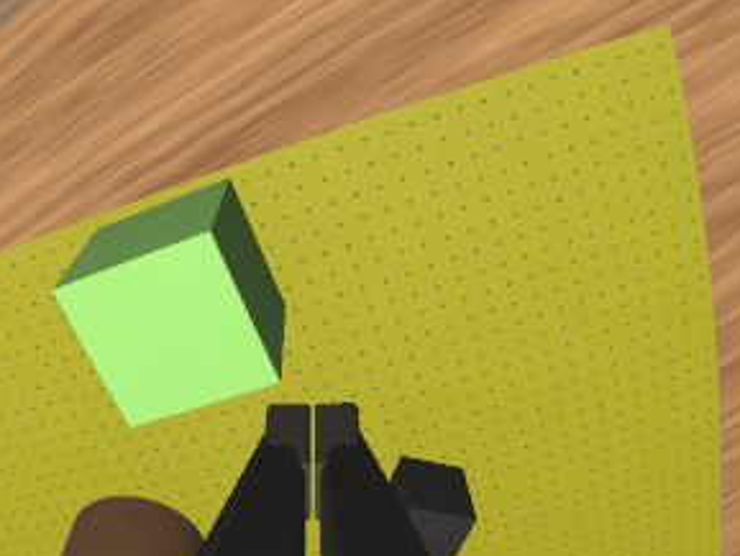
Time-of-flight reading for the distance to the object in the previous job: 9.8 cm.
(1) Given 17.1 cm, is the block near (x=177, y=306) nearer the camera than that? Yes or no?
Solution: No
